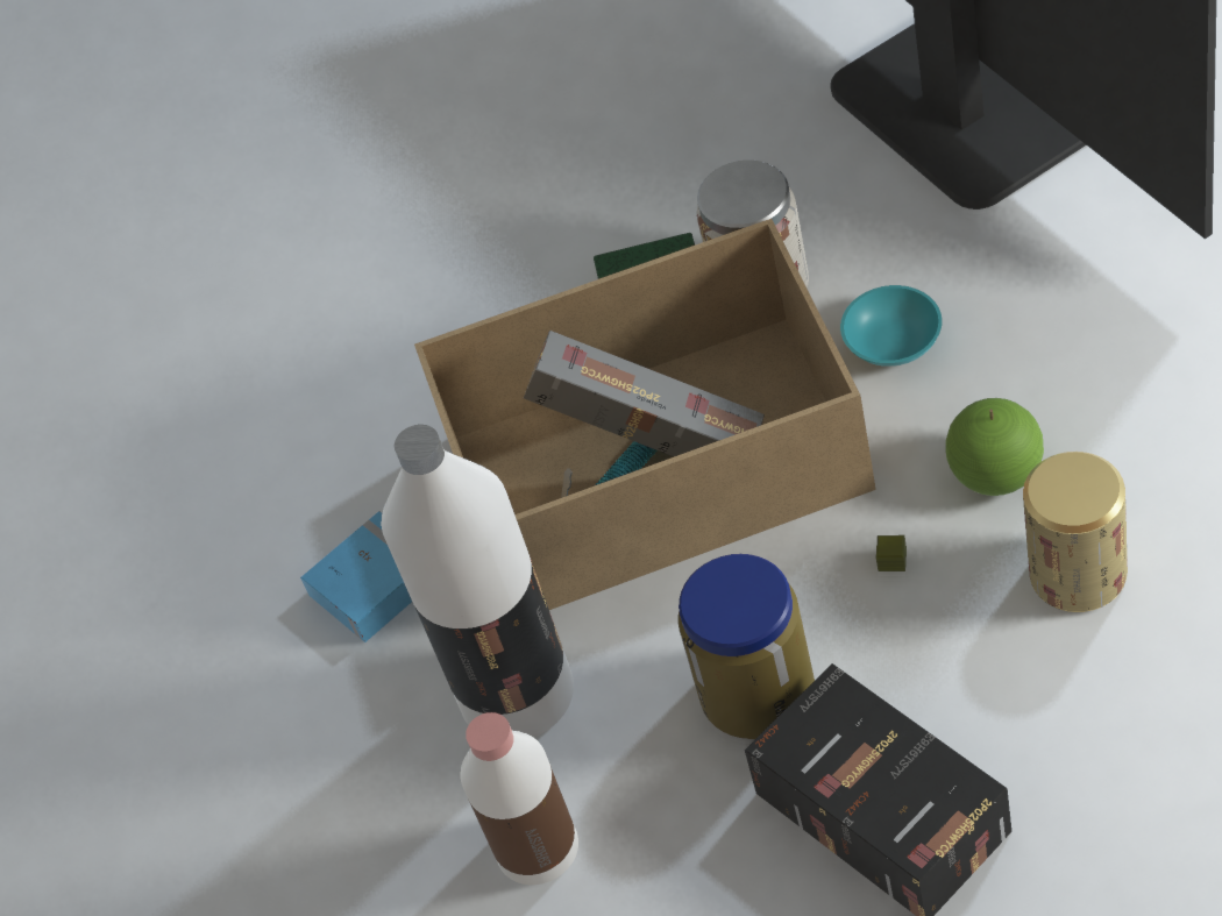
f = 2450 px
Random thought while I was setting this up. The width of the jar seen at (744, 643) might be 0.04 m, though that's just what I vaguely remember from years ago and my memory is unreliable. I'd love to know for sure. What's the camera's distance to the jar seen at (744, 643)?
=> approx. 1.71 m
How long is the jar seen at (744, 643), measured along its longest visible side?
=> approx. 0.13 m
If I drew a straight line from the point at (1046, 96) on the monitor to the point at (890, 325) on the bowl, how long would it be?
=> approx. 0.23 m
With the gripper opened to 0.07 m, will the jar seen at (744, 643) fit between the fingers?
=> no
